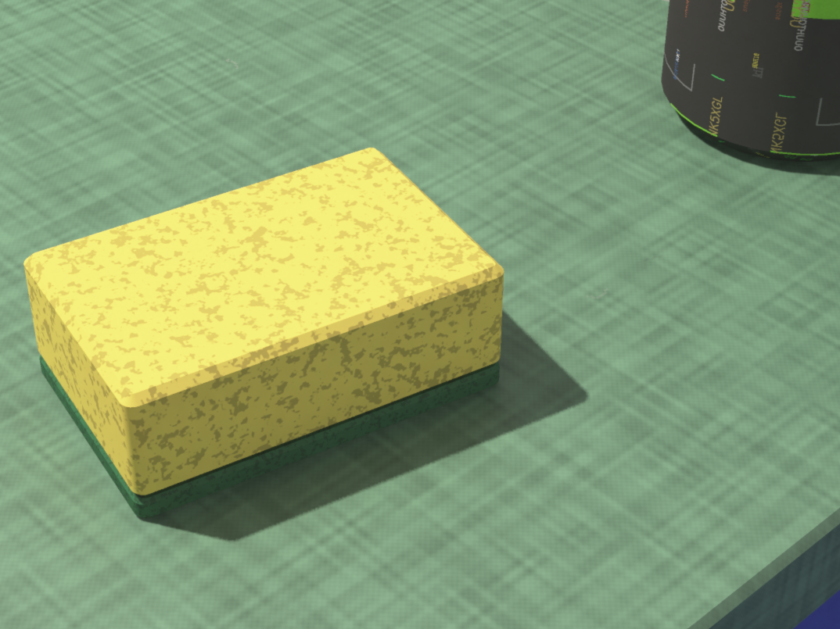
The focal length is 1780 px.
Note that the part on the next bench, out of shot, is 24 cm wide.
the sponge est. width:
7 cm
